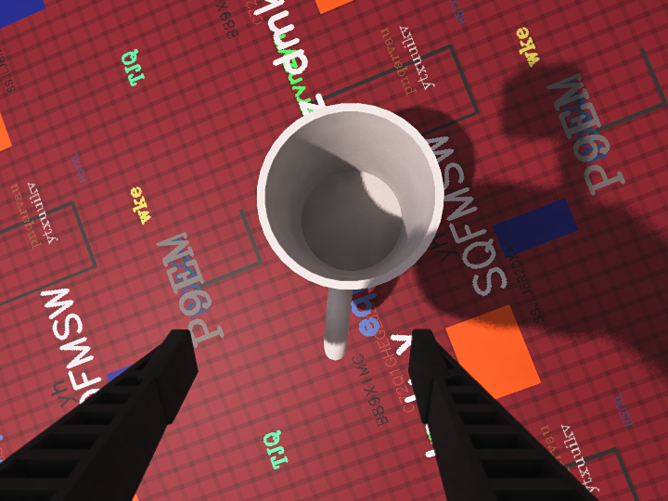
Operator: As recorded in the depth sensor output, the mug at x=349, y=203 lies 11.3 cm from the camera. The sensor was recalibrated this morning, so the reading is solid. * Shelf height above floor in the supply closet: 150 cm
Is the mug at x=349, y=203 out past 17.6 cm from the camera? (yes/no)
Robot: no
